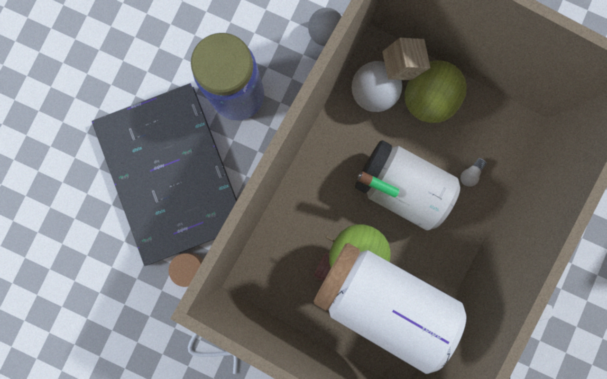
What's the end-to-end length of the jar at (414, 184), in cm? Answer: 10
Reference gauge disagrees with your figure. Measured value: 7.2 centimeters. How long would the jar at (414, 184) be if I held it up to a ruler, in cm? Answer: 7.2
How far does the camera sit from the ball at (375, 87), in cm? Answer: 36.3
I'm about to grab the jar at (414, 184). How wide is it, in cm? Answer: 4.6
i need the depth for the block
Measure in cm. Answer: 34
